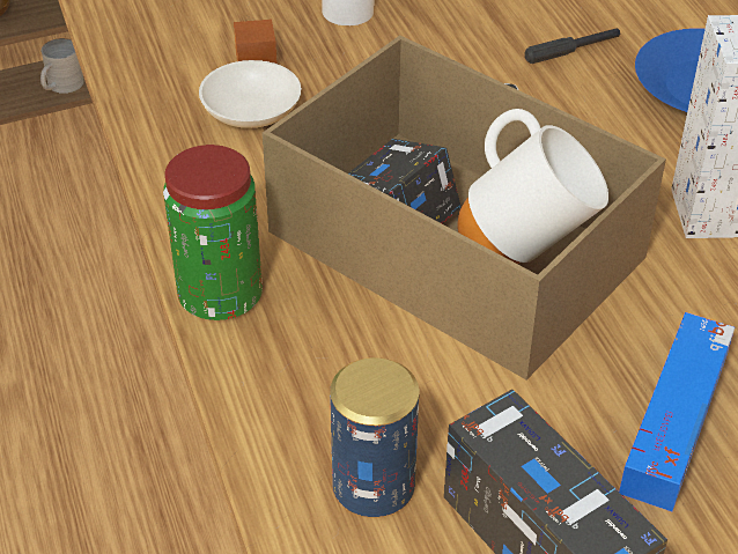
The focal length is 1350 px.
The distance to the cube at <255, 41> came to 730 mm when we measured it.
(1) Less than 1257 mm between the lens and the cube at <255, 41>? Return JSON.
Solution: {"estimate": true}
